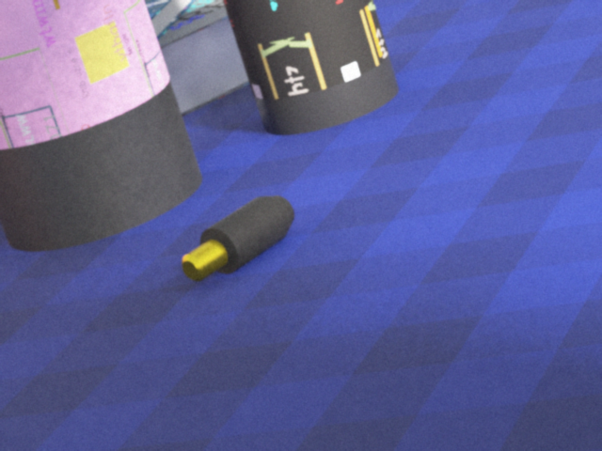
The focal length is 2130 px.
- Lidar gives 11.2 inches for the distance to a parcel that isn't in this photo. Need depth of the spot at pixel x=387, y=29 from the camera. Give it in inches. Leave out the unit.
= 36.5
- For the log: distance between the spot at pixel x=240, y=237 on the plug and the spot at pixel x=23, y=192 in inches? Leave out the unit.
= 4.6
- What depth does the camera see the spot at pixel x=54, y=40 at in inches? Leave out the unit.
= 28.9
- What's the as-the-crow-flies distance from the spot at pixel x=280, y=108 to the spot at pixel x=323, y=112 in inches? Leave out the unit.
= 0.7
